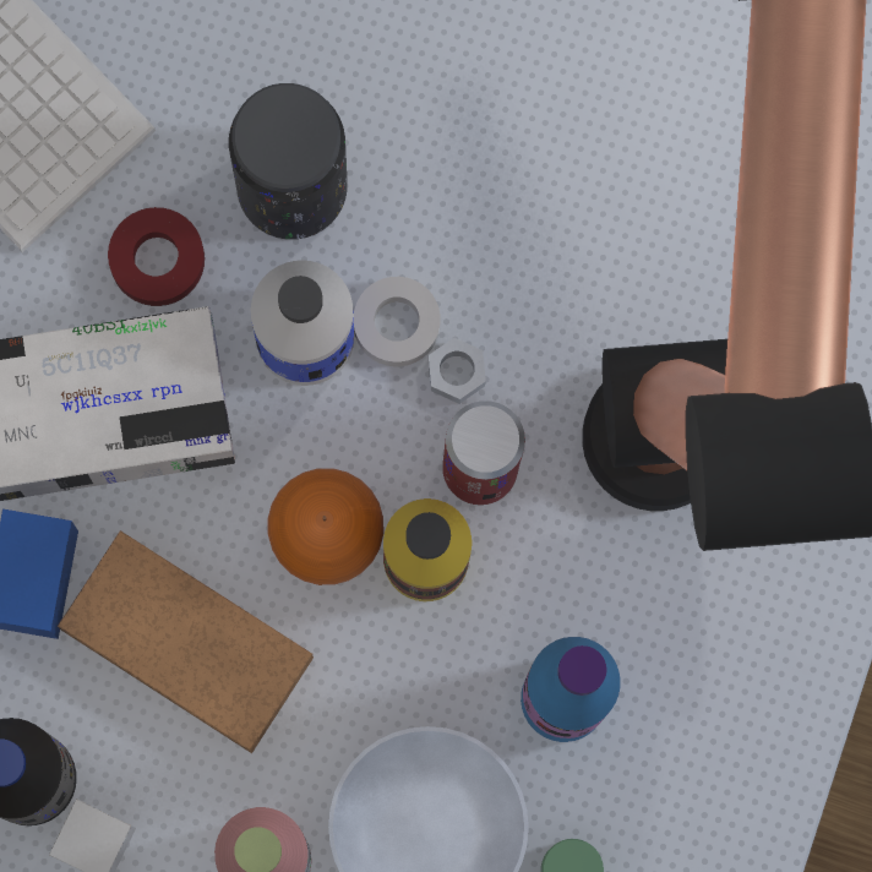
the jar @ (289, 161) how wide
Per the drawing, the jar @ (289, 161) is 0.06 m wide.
0.06 m
